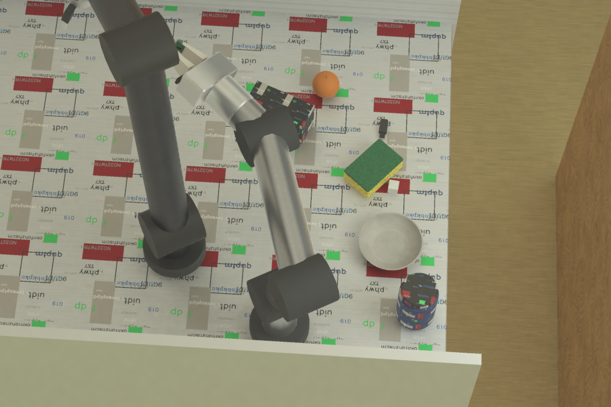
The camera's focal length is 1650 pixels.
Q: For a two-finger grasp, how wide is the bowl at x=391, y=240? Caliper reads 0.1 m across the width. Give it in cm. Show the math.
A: True span = 10.0 cm (as stated)
No estimate is needed, so the answer is 10.0 cm.
